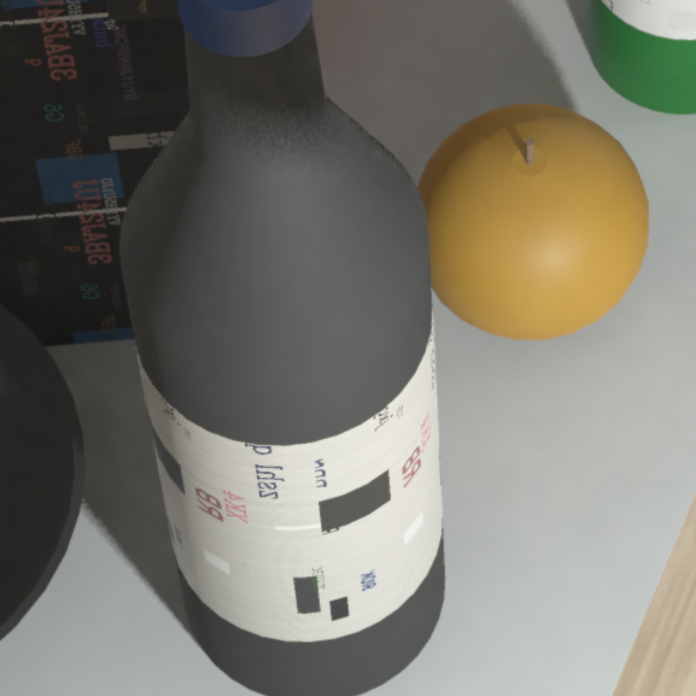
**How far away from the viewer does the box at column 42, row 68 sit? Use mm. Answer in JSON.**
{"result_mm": 969}

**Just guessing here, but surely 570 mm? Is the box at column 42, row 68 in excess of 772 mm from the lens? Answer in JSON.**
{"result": true}

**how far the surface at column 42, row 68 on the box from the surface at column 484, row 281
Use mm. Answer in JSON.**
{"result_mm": 152}

